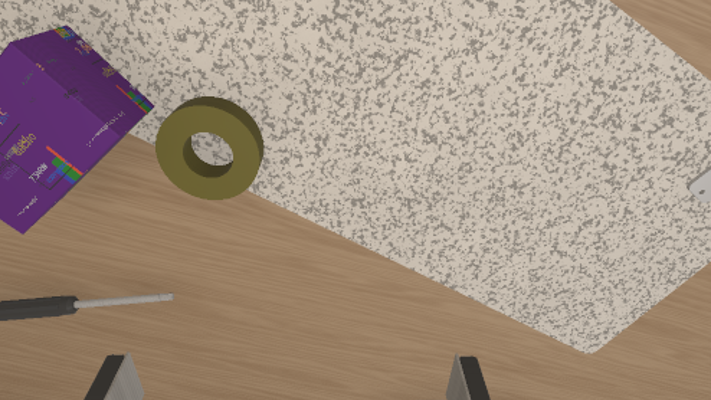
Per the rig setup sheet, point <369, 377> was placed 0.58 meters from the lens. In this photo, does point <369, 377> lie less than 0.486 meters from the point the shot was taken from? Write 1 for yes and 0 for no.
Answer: 0
